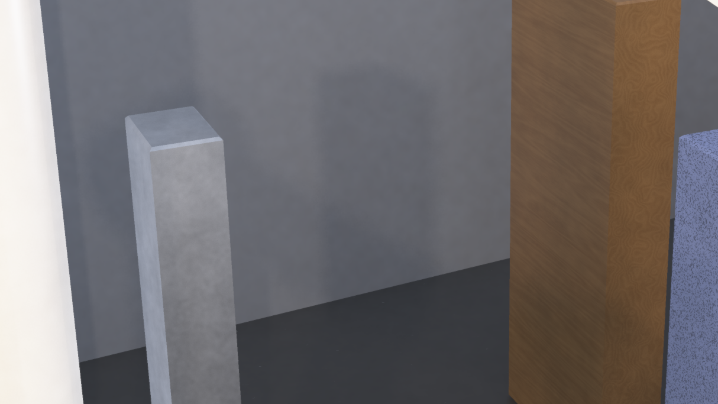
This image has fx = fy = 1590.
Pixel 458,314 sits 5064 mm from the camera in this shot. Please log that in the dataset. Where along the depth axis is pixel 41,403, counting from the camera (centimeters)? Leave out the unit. 128.1
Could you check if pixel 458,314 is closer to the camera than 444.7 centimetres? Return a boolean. False
